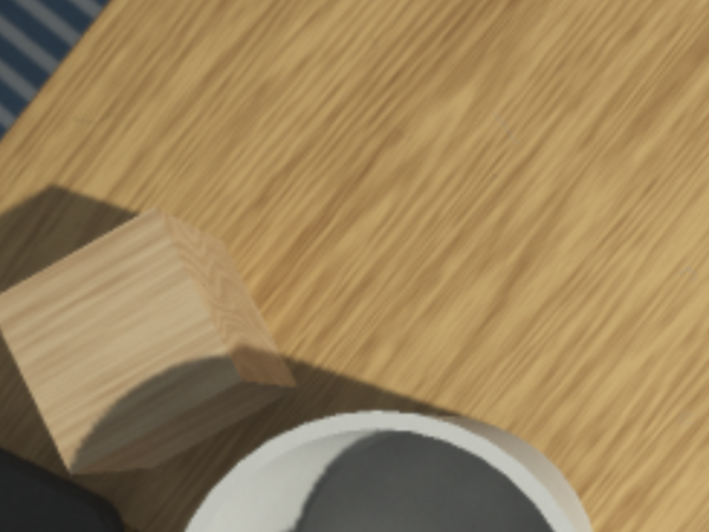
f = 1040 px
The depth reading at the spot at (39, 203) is 281 mm.
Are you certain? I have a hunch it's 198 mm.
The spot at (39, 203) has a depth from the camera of 281 mm.
